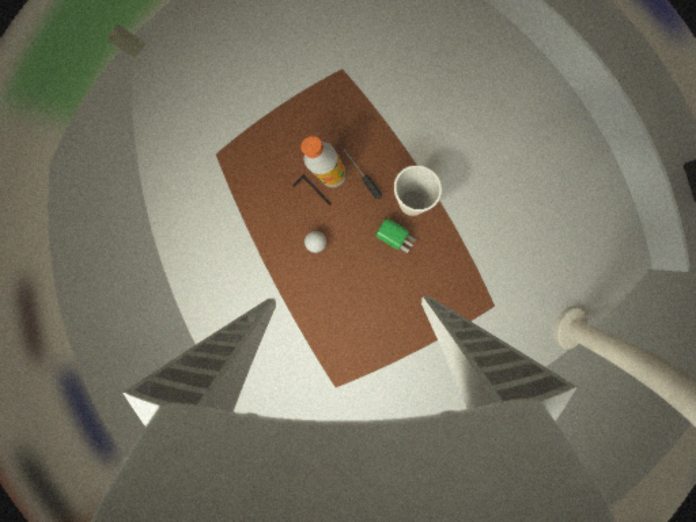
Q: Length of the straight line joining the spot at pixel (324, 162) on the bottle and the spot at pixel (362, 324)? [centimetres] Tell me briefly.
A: About 29.5 cm, straight-line.
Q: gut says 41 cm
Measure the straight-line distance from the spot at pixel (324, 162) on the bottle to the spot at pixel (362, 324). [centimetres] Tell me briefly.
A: Roughly 29.5 cm.
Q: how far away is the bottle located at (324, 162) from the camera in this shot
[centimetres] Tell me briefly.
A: Roughly 36.4 cm.
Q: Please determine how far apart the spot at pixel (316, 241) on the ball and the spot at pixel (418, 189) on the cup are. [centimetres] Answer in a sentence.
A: It's about 20.2 cm.
